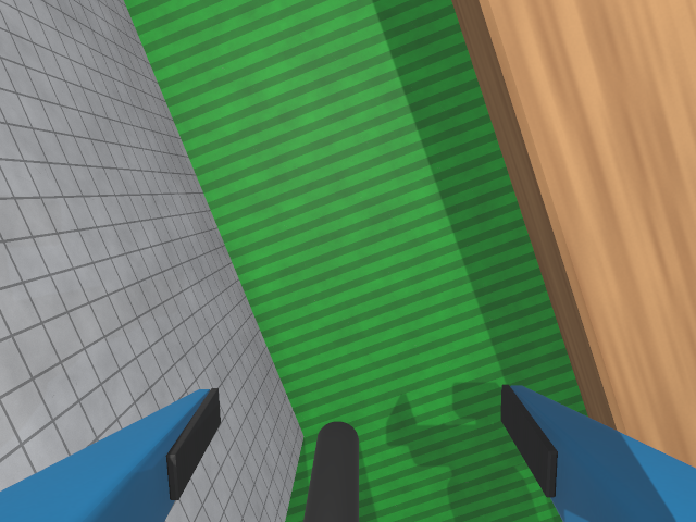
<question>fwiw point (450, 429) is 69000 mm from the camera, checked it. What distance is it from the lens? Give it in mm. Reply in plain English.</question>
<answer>That 69000 mm doesn't fit this picture. I'd estimate 1055 mm.</answer>
